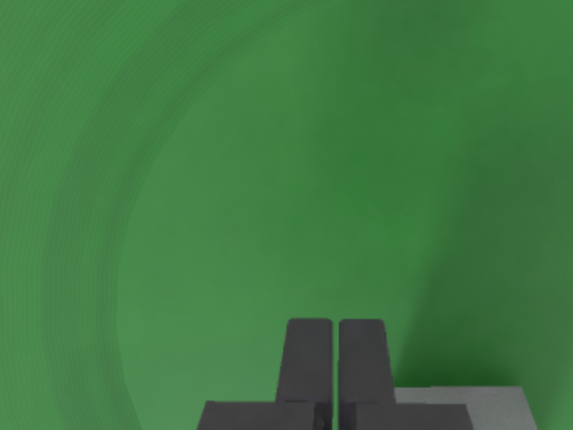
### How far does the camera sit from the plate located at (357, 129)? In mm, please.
141 mm

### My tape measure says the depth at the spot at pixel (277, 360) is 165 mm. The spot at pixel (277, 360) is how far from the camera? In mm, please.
165 mm

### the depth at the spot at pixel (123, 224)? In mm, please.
158 mm

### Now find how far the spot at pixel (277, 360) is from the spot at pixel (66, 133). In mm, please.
68 mm

